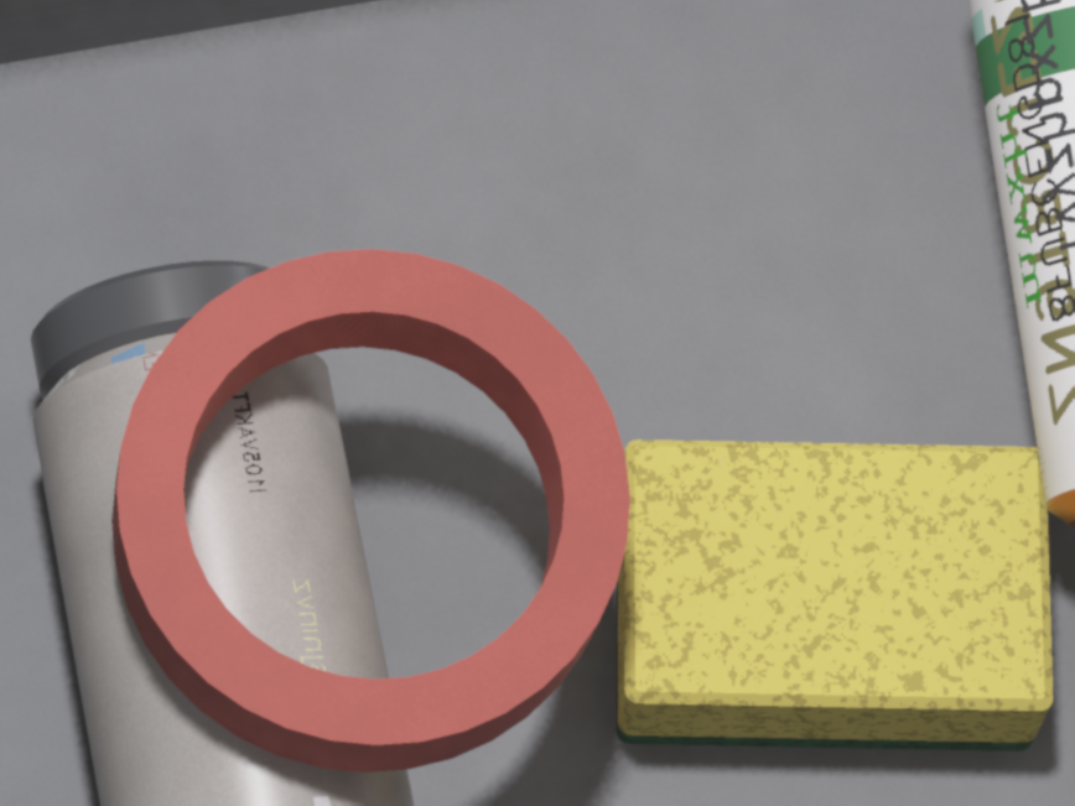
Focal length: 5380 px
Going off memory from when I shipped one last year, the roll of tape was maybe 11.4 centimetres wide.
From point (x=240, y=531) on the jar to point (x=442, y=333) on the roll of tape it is 5.8 centimetres.
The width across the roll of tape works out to 10.2 centimetres.
